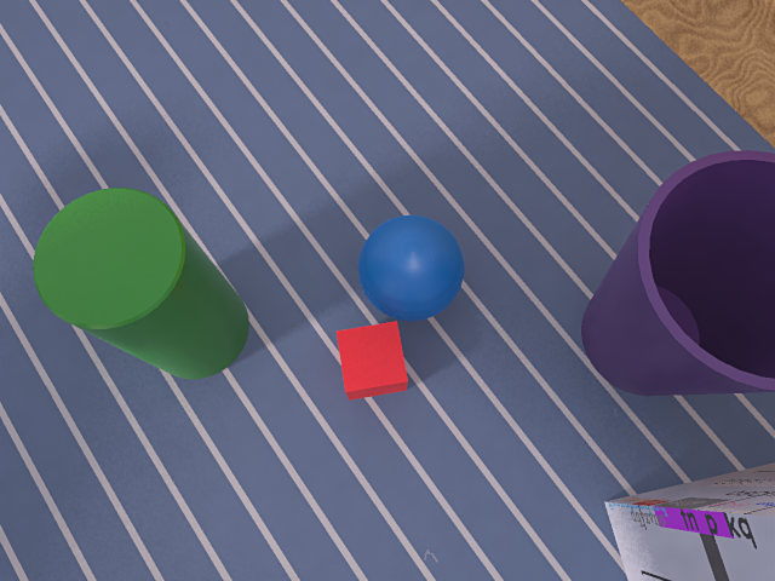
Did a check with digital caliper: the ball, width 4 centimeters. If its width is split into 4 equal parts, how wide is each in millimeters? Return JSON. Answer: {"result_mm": 10}
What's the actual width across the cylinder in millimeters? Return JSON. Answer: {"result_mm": 44}
